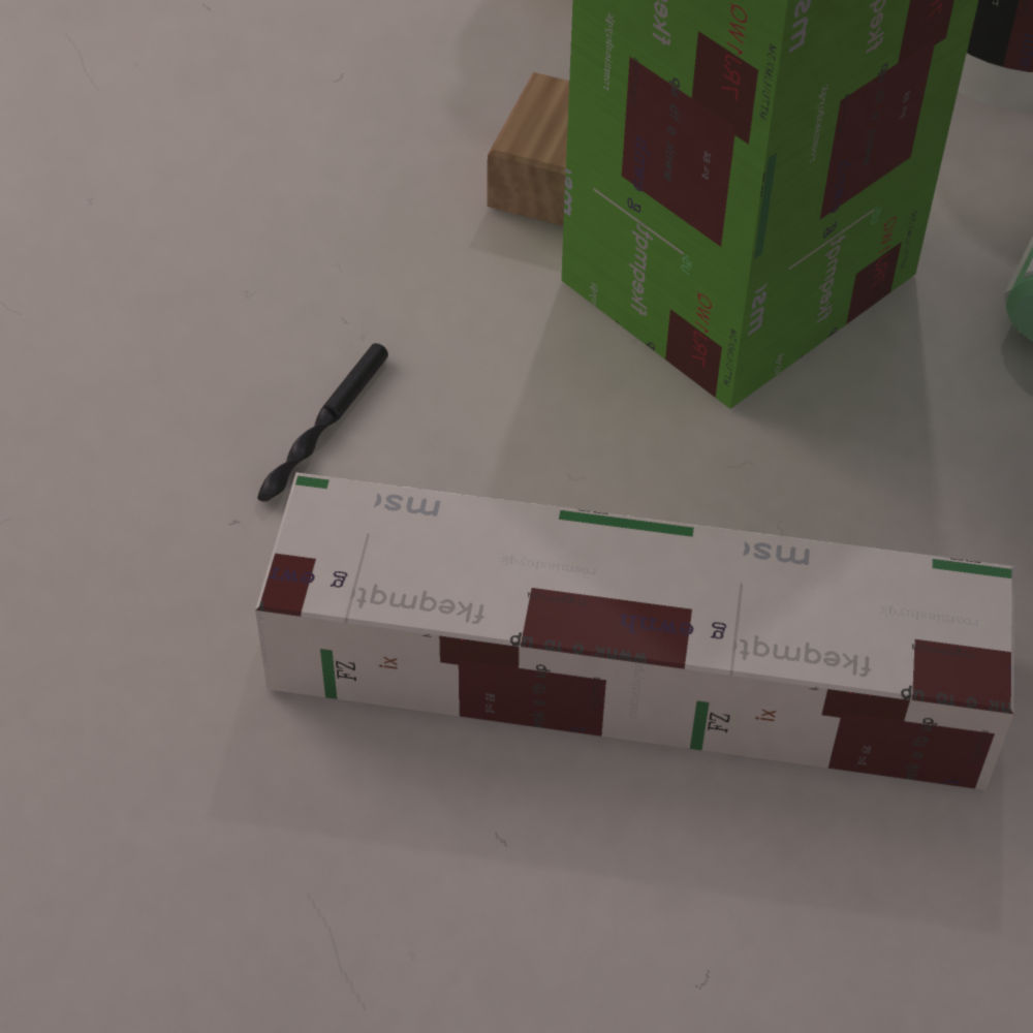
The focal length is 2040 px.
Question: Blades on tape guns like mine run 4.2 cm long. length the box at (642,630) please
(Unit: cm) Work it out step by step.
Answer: Depth ≈ 46.5 cm
Edge pixels: (266, 577), (1013, 680)
Size in the image = √((1013 − 266)² + (680 − 577)²) = 754 px
True size = depth × size in the image ÷ focal length = 46.5 × 754 ÷ 2040 = 17.2 cm
